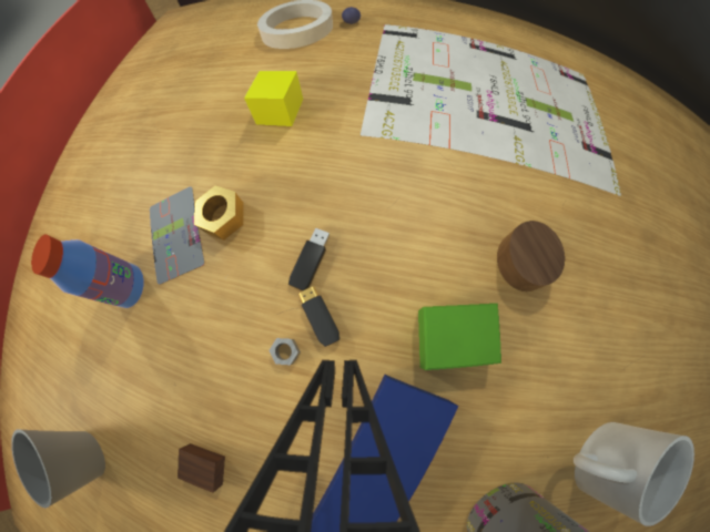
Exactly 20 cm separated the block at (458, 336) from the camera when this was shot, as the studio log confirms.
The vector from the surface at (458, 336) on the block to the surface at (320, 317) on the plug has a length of 9.9 cm.
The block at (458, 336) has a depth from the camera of 20 cm.
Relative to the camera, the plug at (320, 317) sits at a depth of 22.1 cm.
